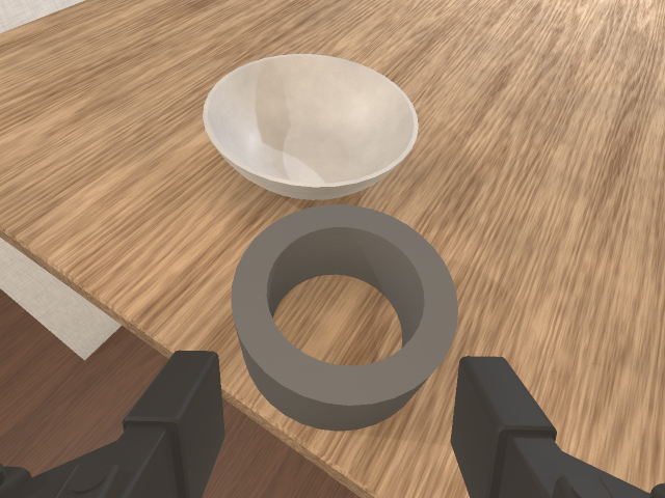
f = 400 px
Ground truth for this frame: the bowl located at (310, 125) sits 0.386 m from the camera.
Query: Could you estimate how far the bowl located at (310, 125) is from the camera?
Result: 0.386 m
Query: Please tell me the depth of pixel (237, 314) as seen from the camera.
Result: 0.21 m
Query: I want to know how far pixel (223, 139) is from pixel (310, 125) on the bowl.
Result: 0.096 m
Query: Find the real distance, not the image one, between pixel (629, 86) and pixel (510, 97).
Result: 0.166 m
